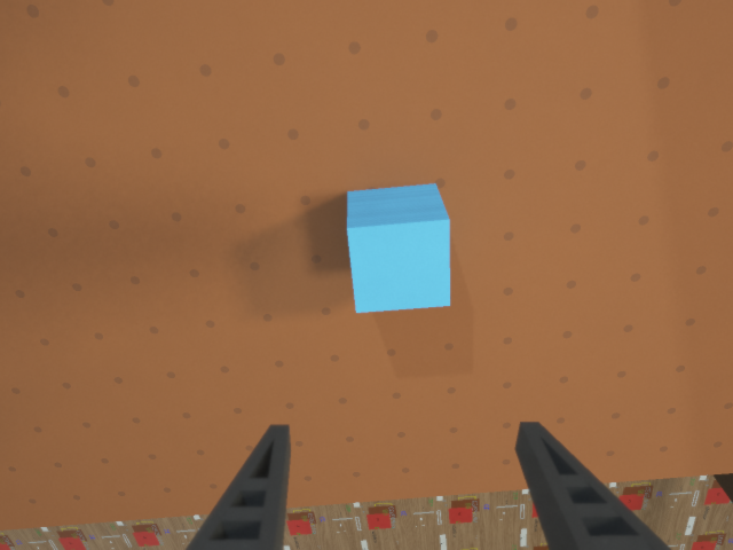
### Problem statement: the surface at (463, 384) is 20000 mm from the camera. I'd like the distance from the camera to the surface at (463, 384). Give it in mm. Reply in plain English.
Roughly 327 mm. The 20000 mm figure must have the wrong number or unit.

